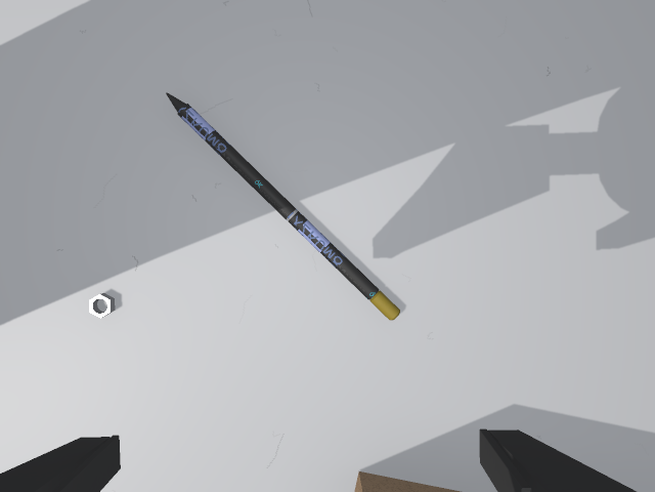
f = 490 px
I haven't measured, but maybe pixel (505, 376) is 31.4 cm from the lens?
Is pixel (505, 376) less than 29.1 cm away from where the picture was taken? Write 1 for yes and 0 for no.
1
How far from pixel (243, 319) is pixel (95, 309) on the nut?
~6.8 cm
